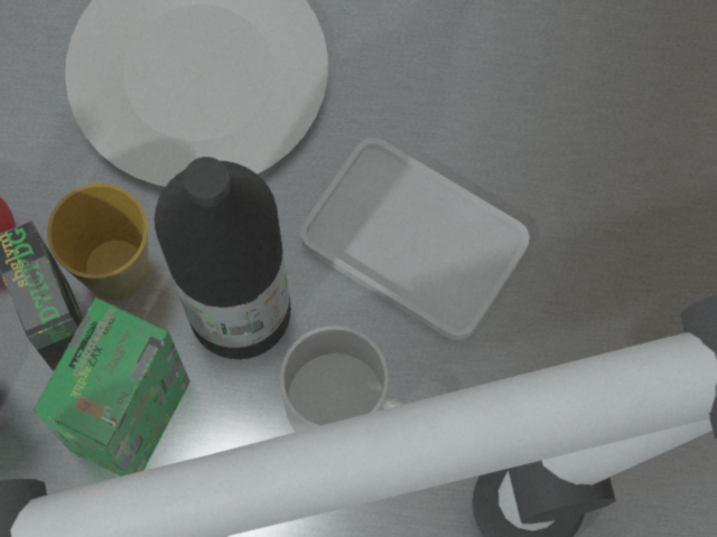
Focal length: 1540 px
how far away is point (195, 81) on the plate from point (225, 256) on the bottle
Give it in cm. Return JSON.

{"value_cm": 35.1}

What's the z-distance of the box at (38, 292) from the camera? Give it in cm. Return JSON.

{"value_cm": 115.4}

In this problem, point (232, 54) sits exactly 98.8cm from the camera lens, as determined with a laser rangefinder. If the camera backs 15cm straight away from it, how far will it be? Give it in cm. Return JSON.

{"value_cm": 113.8}

